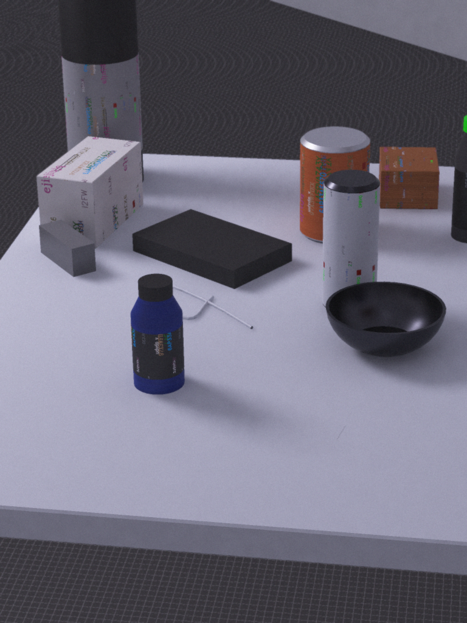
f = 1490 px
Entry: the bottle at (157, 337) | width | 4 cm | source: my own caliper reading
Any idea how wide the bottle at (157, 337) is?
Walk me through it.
Physical span ≈ 4.0 cm (your figure)
Answer: 4.0 cm
